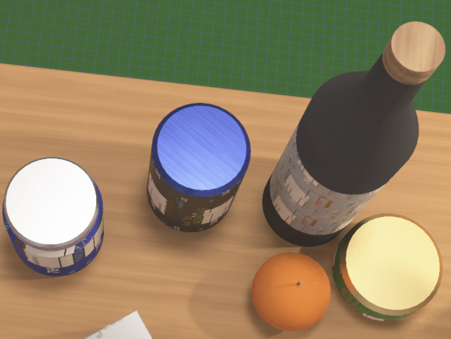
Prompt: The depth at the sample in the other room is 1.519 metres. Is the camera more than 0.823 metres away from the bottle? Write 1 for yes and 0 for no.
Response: 0

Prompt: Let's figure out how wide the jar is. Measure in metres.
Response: around 0.074 metres

